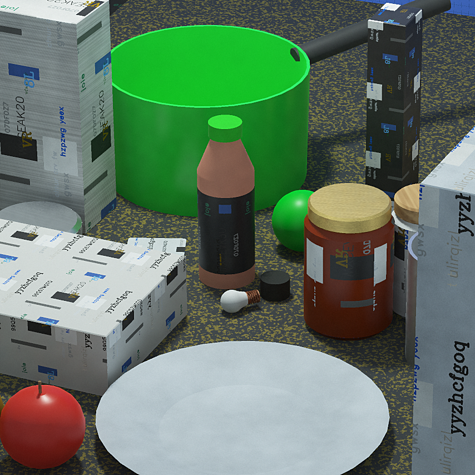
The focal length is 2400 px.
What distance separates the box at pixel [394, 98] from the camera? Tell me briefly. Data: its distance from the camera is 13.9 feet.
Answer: The depth is 13.9 feet.
